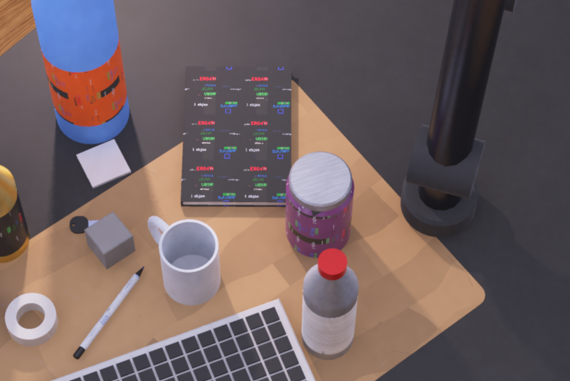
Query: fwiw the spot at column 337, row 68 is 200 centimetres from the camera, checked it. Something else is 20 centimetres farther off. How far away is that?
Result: 220 centimetres
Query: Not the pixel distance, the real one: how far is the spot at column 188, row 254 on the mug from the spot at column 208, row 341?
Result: 12 centimetres
